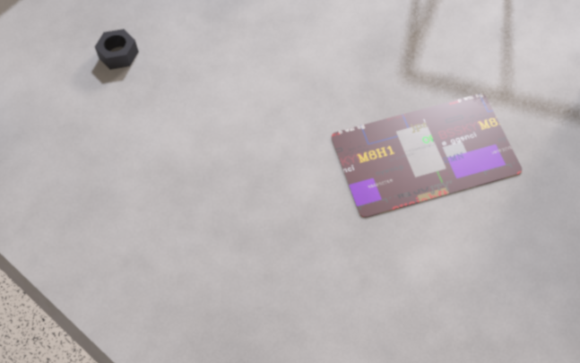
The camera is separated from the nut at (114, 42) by 54.8 centimeters.
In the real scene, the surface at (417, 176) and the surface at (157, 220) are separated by 13 centimeters, point to point.
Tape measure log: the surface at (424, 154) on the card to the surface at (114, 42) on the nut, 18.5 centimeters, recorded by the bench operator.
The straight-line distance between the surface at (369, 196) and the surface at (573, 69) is 13.8 centimeters.
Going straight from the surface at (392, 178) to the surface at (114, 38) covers 17.6 centimeters.
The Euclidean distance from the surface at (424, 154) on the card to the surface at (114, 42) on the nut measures 18.5 centimeters.
